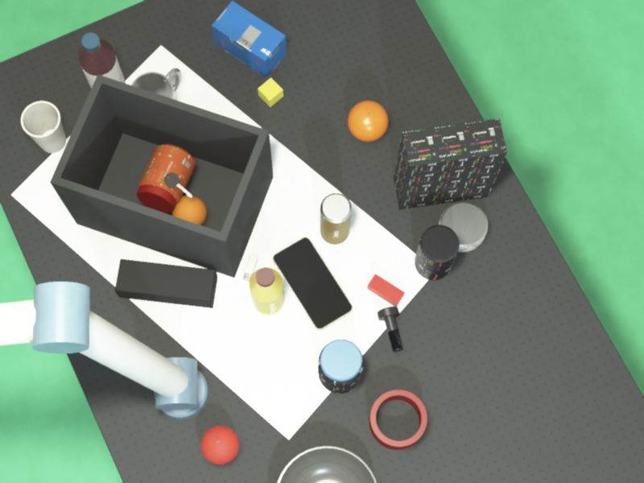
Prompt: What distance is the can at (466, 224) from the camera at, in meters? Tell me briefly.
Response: About 2.04 m.

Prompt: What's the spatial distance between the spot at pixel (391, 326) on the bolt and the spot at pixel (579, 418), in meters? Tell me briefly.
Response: roughly 0.35 m

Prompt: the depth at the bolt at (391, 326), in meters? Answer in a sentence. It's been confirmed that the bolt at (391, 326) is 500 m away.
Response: 500 m can't be right. It looks like about 1.99 m.

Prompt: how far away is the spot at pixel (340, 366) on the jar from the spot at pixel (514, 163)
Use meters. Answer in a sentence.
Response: That's roughly 1.31 m.

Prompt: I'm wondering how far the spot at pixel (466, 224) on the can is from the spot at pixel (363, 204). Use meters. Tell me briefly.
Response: ~0.19 m

